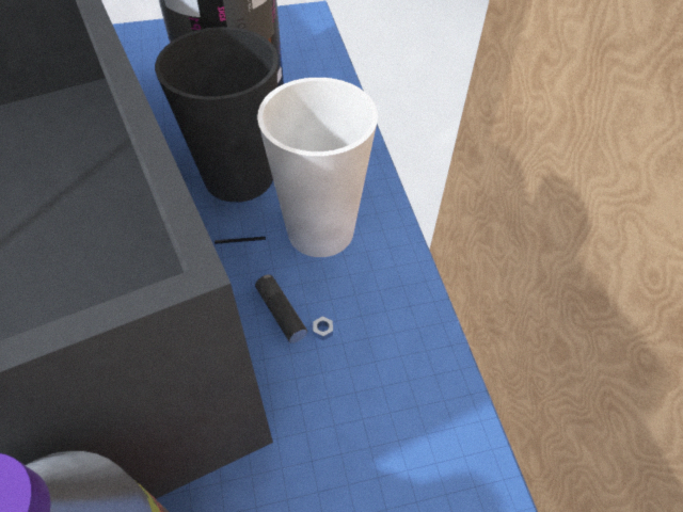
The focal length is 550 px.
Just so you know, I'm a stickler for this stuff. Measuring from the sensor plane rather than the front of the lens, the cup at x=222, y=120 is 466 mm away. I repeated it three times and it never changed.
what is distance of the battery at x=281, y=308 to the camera The depth is 472 mm.
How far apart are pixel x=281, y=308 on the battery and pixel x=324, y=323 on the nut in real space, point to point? 41 mm
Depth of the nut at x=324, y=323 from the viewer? That's 481 mm.
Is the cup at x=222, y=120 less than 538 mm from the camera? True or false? true
